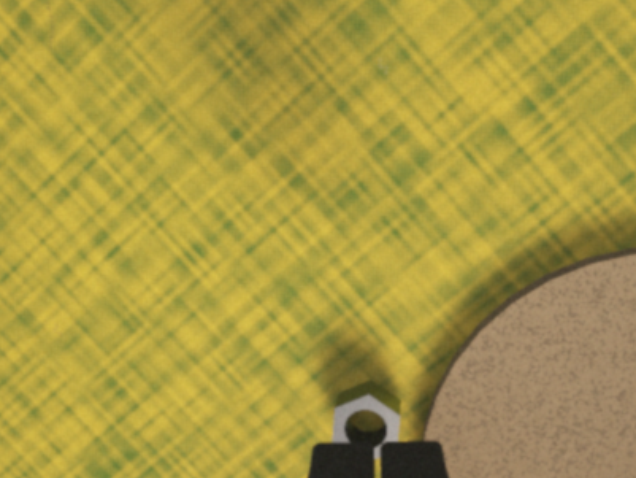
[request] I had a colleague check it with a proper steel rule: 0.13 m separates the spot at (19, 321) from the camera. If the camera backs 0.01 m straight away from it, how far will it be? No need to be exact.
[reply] 0.14 m
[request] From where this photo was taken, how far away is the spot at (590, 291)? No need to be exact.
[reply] around 0.11 m
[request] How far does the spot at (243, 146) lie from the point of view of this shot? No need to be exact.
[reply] around 0.12 m
